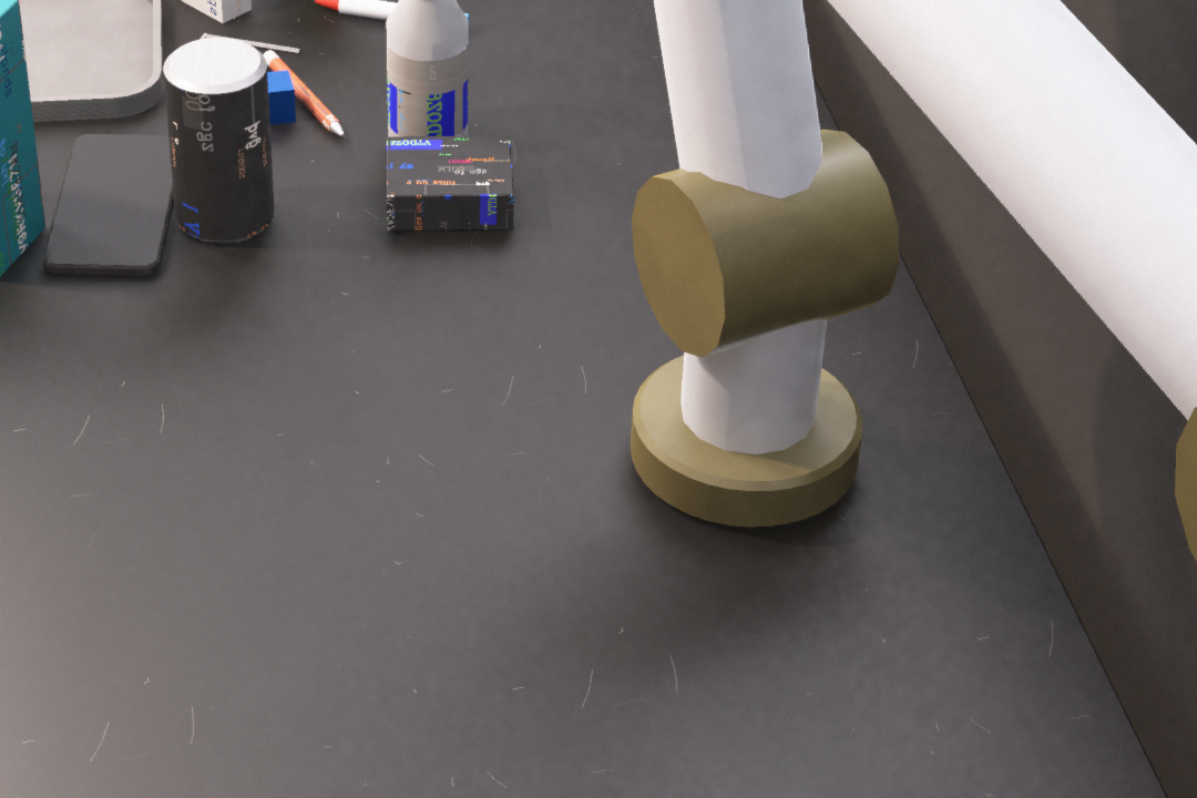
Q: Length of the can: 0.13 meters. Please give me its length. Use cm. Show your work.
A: Actual size = 13.0 cm, as given
Answer: 13.0 cm
